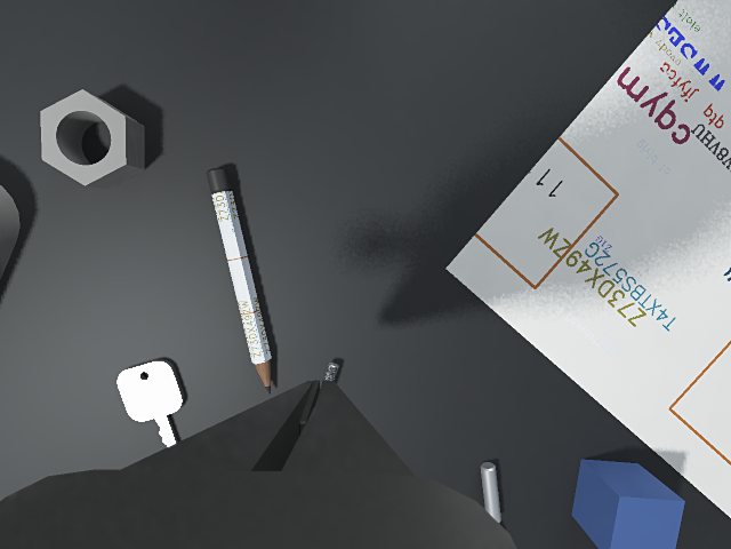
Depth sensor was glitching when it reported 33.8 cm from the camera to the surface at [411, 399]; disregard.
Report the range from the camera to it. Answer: 20.8 cm
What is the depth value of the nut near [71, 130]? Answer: 17.8 cm
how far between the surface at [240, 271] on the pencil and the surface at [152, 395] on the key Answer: 7.1 cm
